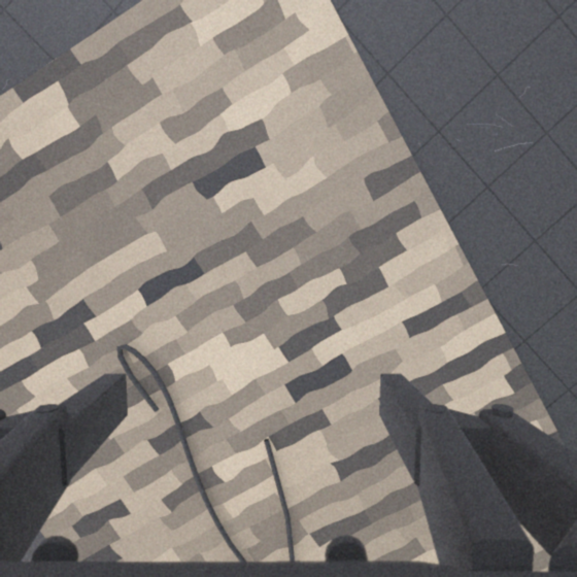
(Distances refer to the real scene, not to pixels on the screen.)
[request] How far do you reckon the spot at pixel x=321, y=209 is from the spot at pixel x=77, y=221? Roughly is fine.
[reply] About 0.12 meters apart.
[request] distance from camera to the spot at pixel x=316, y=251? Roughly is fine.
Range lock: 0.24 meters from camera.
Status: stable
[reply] According to the information above, 0.24 meters.
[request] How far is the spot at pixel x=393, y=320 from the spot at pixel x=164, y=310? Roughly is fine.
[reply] It comes to 0.12 meters.
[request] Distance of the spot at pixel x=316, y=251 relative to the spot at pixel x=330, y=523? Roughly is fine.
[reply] Straight line: 0.16 meters.
